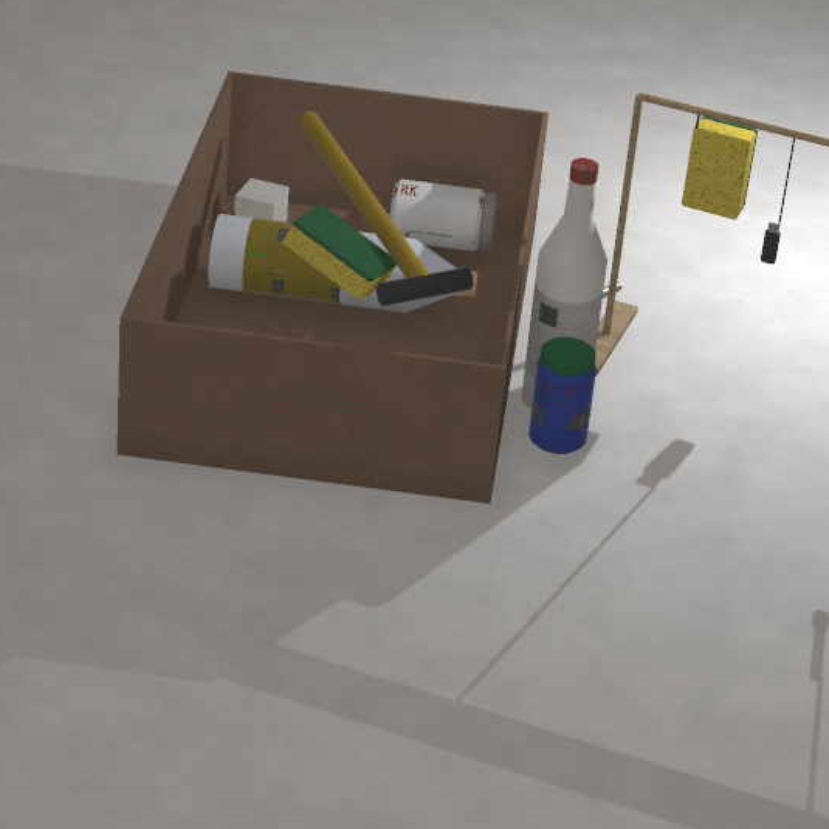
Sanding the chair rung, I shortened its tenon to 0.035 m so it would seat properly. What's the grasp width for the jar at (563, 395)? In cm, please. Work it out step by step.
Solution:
Depth ≈ 264.9 cm
Endpoints: (533, 391), (590, 398)
Size in the image = sqrt((590 - 533)^2 + (398 - 391)^2) = 57 px
Focal length ≈ 2450 px
Physical size = depth * size in the image / focal length = 264.9 * 57 / 2450 = 6.2 cm
